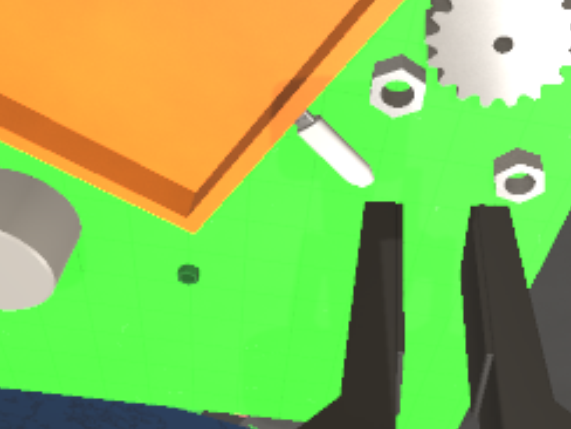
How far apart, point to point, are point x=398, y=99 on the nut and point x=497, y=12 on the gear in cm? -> Approximately 5.5 cm.
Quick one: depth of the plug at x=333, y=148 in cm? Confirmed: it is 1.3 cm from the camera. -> That 1.3 cm doesn't fit this picture. I'd estimate 26.7 cm.
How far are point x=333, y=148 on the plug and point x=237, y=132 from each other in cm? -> Approximately 3.8 cm.
